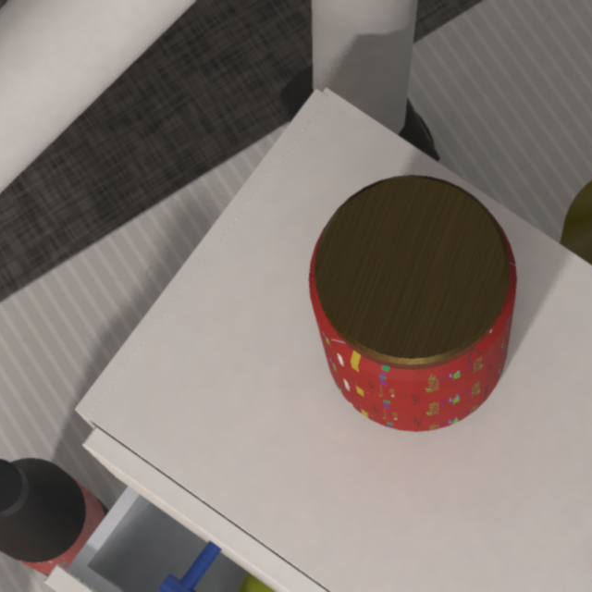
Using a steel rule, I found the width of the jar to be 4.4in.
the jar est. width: 4.4in.
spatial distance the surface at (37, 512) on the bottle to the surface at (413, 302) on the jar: 20.3in.
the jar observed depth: 42.7in.
